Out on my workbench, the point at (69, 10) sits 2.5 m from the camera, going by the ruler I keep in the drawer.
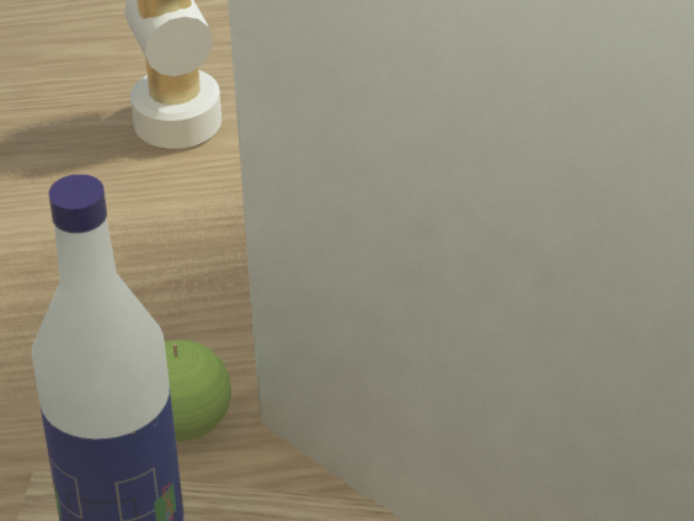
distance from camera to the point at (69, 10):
2.5 m
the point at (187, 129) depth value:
2.28 m
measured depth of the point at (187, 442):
1.98 m
